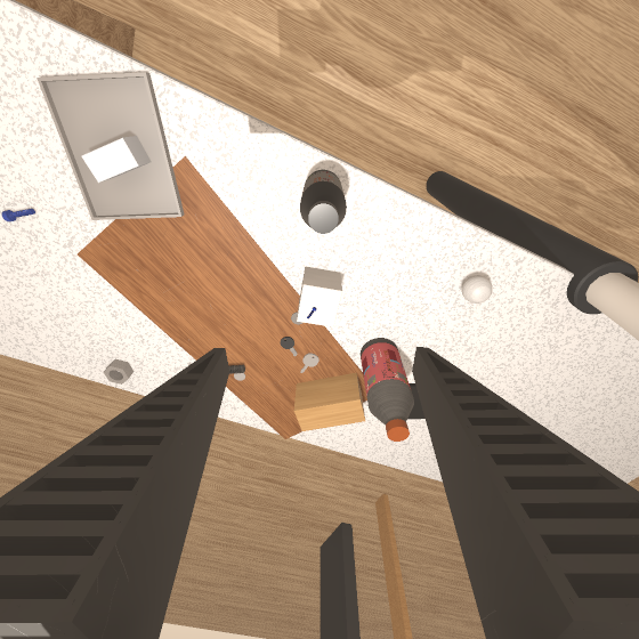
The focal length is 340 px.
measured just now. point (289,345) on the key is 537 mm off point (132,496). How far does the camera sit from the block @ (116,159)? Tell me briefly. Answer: 411 mm.
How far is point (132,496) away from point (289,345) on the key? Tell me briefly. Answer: Straight line: 537 mm.
